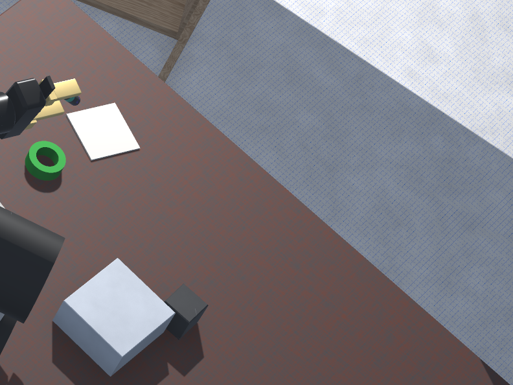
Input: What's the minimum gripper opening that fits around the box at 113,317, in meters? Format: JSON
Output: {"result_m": 0.12}
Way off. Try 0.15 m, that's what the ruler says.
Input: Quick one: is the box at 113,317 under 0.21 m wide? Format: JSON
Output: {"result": true}
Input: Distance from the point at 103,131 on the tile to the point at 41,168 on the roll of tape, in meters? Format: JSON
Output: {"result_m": 0.17}
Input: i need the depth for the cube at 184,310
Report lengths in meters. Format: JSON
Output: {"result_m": 4.32}
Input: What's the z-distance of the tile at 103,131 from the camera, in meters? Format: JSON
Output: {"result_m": 4.55}
